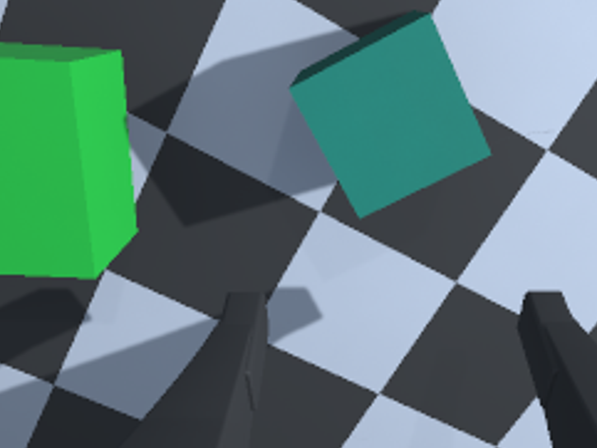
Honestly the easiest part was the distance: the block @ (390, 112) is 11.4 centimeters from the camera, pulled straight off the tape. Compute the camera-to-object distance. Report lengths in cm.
11.4 centimeters.
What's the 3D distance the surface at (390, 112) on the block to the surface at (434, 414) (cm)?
10.4 centimeters
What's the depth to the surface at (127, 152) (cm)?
15.1 centimeters from the camera.
